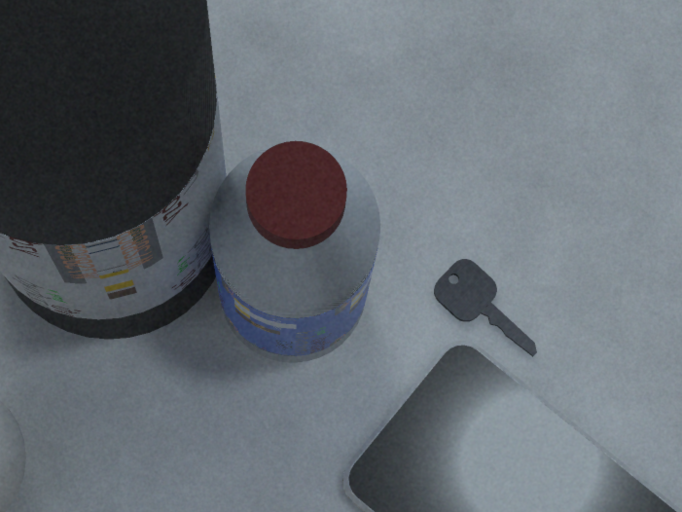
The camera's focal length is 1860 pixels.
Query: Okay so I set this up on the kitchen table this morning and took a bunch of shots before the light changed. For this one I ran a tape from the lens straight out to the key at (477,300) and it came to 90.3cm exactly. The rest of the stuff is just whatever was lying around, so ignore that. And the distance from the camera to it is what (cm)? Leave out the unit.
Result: 90.3
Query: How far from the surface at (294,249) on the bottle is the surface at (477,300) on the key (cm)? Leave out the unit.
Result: 19
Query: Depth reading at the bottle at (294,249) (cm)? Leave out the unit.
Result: 73.5
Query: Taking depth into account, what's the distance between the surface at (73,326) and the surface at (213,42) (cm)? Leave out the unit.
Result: 16.3
